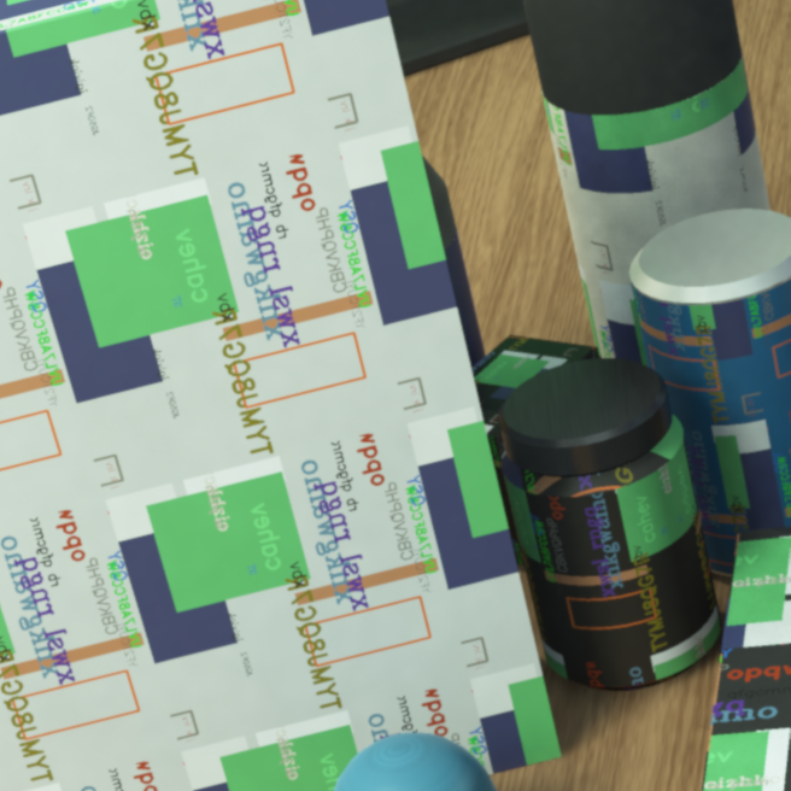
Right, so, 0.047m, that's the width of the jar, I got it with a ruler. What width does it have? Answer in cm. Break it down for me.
Real size = 4.7 cm, as given
No estimate is needed, so the answer is 4.7 cm.
